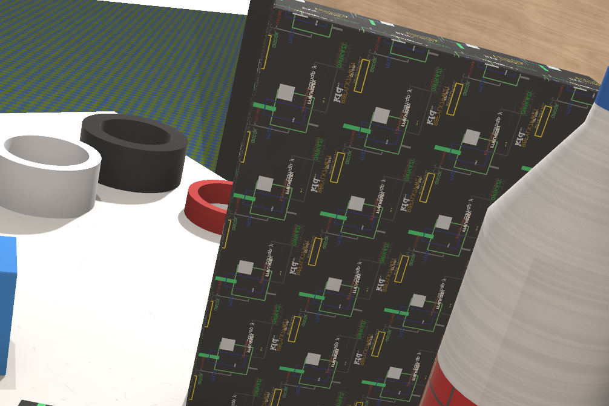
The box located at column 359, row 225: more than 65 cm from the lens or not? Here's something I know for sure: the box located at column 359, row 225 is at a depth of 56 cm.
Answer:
no
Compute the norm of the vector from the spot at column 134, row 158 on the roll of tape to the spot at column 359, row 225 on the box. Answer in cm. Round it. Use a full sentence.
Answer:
The straight-line distance between the spot at column 134, row 158 on the roll of tape and the spot at column 359, row 225 on the box is 50 cm.
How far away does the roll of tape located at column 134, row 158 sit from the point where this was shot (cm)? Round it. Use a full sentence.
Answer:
The camera sees the roll of tape located at column 134, row 158 at a depth of 97 cm.
